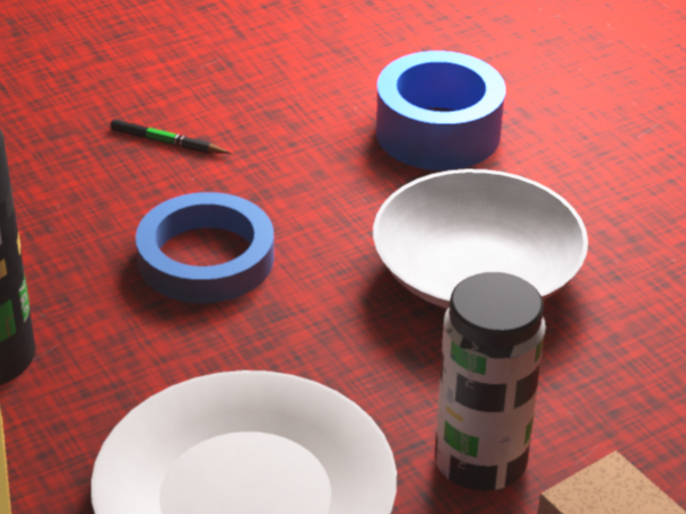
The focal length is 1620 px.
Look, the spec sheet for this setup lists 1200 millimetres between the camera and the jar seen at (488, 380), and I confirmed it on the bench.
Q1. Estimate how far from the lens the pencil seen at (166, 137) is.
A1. 1633 millimetres

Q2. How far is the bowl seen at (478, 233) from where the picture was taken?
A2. 1529 millimetres

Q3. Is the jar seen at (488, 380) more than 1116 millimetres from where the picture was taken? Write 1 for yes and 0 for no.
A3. 1

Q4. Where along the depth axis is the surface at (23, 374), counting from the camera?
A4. 1383 millimetres

